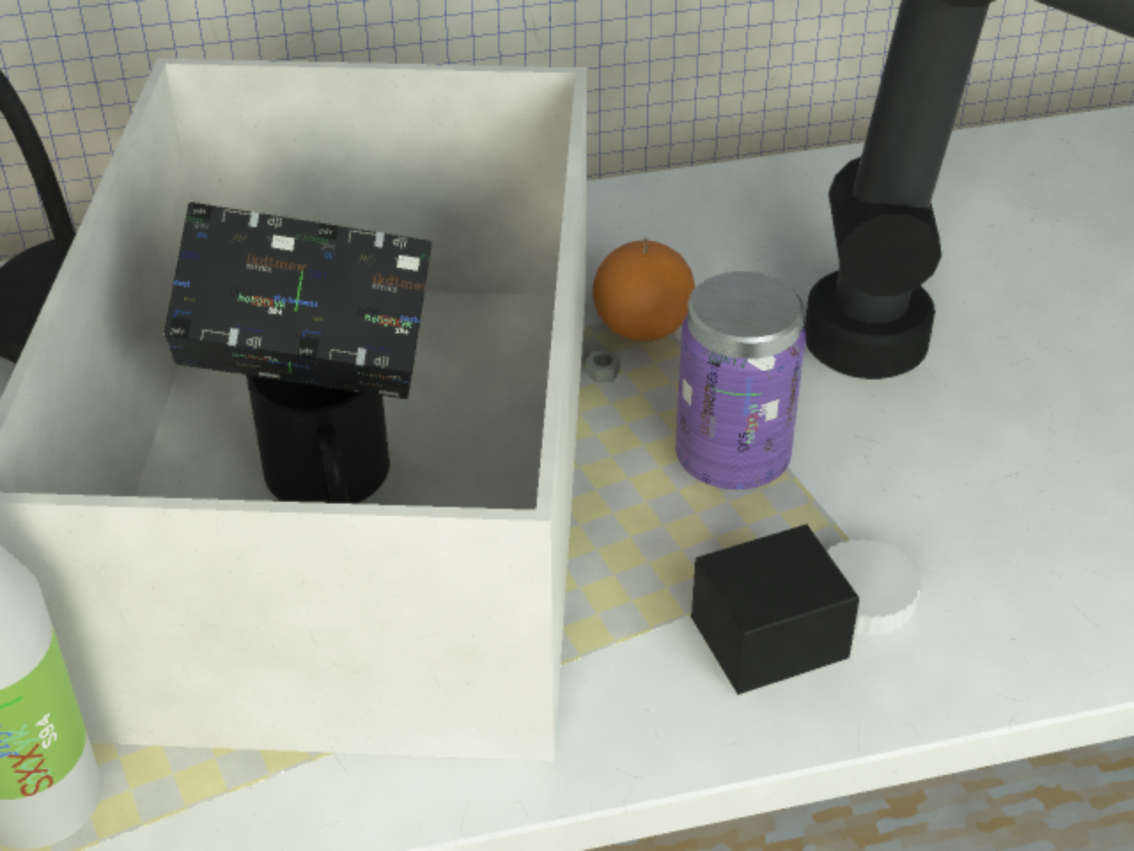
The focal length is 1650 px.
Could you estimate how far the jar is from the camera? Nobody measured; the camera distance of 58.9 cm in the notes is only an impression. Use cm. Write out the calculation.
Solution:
True size ~ 12.6 cm
Endpoints: (728, 488), (750, 271)
Size in the image = sqrt((750 - 728)**2 + (488 - 271)**2) = 218 px
Distance = focal length * true size / size in the image = 1650 * 12.6 / 218 = 95.4 cm
